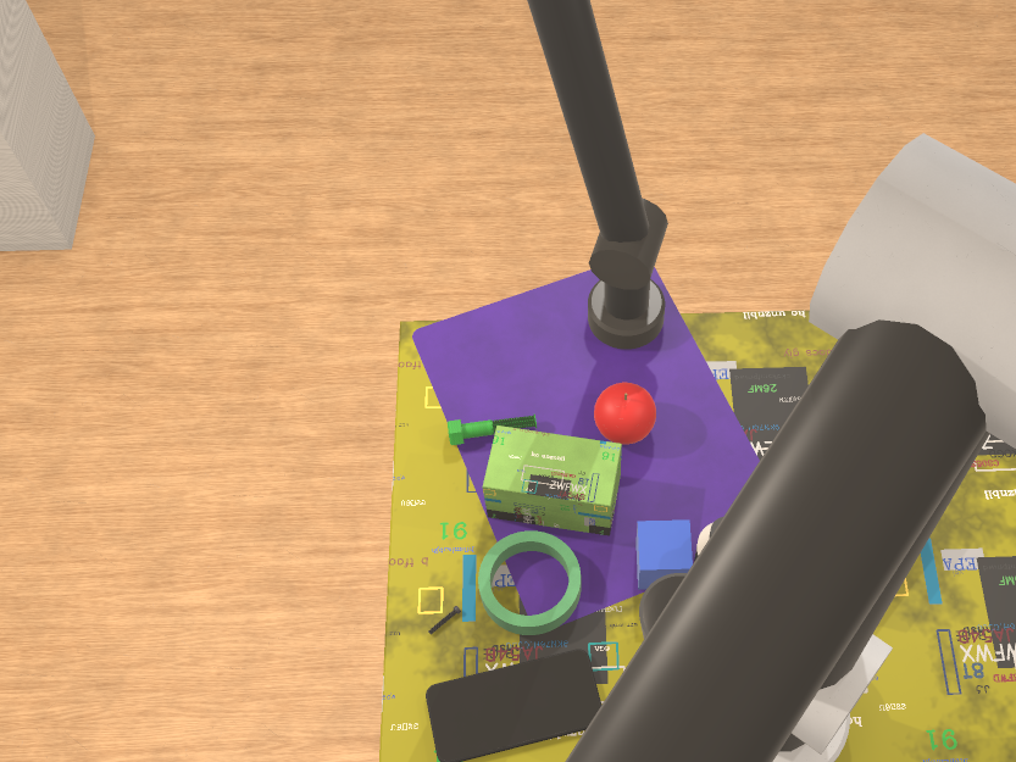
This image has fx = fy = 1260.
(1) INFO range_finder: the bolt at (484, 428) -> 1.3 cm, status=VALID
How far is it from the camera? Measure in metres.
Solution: About 1.294 meters, going by the photo. Is 1.3 cm a typo?
